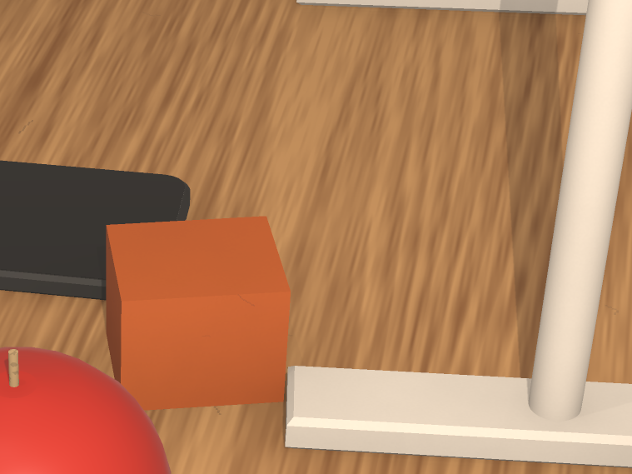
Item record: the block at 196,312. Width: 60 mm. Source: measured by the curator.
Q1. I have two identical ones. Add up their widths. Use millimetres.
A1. That would be 120 millimetres.

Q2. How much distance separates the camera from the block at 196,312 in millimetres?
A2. That's 625 millimetres.

